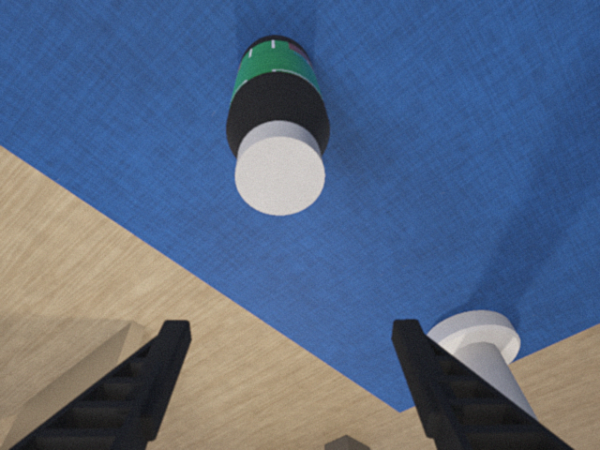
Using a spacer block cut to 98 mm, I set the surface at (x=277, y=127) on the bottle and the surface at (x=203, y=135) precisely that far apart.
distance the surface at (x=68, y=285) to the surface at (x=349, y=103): 1081 mm
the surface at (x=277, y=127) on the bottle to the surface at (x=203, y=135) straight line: 98 mm
